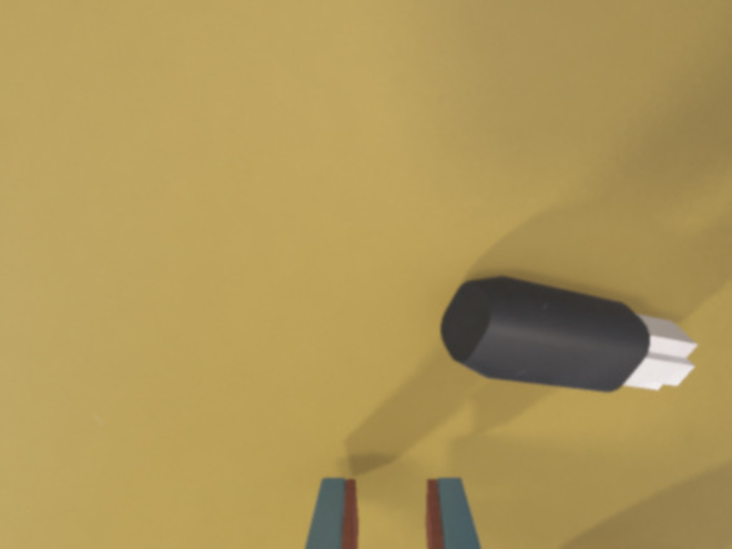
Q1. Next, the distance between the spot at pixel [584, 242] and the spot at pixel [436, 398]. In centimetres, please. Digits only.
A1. 4

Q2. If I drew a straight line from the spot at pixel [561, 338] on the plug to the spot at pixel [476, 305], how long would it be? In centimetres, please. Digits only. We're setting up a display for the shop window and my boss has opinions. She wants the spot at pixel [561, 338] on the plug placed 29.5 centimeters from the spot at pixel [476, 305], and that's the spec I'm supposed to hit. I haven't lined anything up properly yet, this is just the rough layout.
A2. 1.4

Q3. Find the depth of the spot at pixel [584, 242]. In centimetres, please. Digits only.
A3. 9.1

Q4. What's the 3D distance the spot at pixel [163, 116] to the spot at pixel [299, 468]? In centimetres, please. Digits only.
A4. 7.2

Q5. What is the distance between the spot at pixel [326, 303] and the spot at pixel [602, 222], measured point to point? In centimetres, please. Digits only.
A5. 4.7

